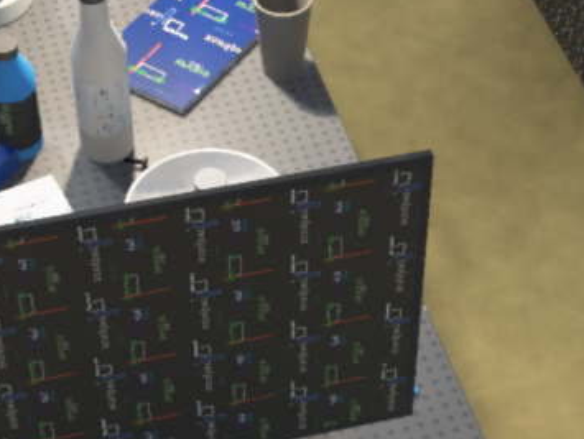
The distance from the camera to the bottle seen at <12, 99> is 6 ft.
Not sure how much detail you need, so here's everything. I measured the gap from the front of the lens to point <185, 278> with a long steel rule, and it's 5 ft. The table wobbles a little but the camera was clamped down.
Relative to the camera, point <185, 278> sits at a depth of 5 ft.
